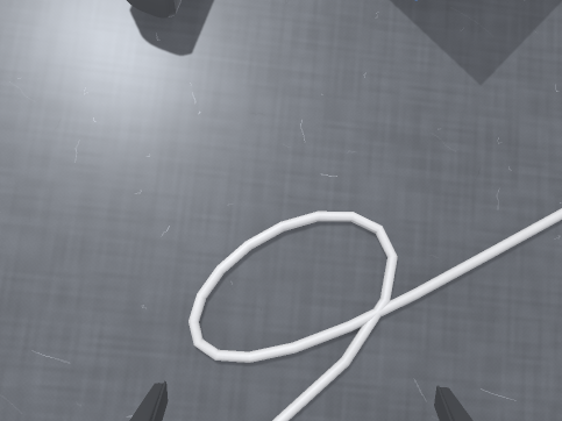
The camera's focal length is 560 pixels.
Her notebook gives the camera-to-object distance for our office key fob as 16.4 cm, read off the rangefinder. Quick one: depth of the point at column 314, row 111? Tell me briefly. Roughly 26.5 cm from the viewpoint.
